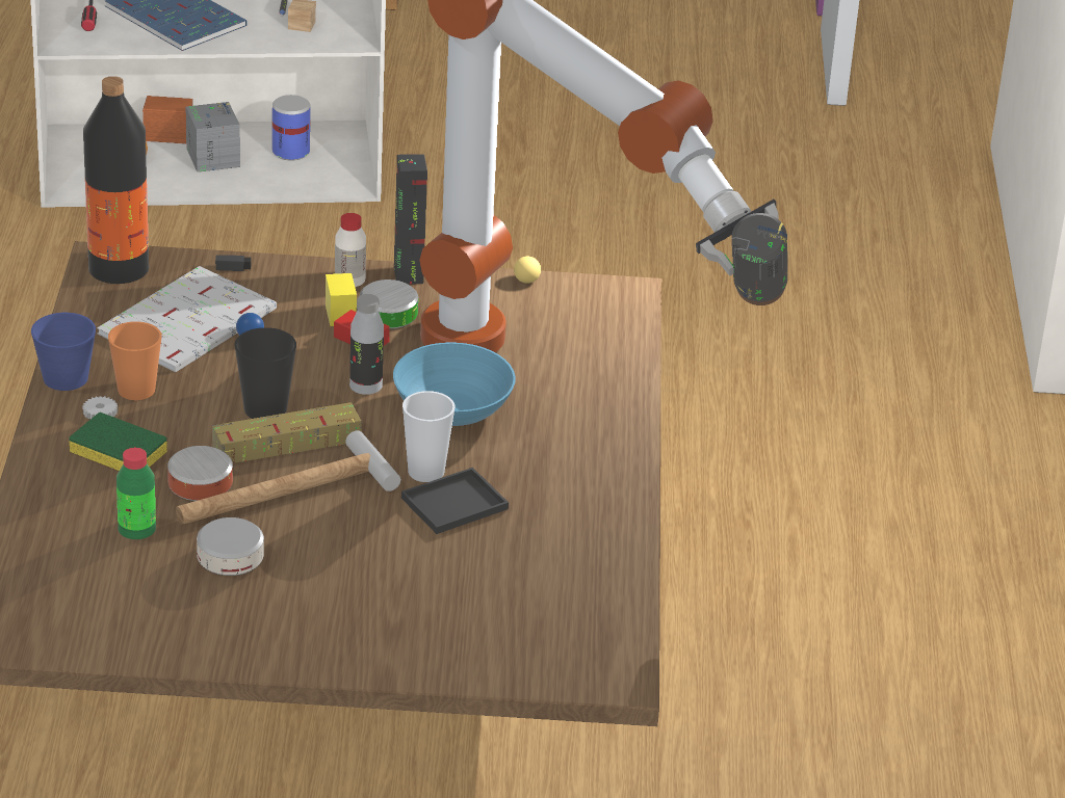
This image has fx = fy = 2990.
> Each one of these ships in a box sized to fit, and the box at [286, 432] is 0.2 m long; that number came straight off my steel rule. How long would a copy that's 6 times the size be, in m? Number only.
1.2
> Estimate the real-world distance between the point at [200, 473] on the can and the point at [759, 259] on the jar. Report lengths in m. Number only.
0.77
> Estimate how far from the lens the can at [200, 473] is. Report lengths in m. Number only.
3.89
